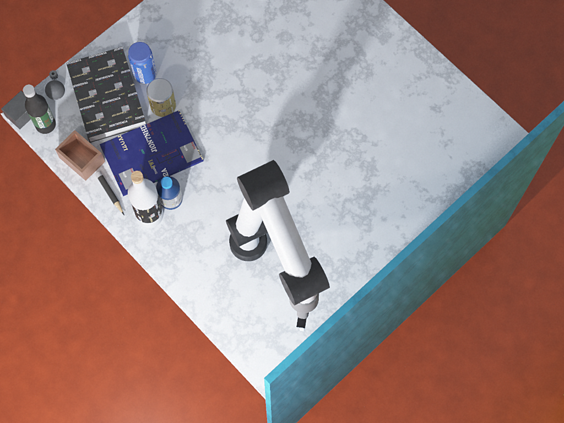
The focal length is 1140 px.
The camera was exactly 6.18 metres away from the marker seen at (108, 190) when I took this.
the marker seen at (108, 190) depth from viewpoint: 6.18 metres
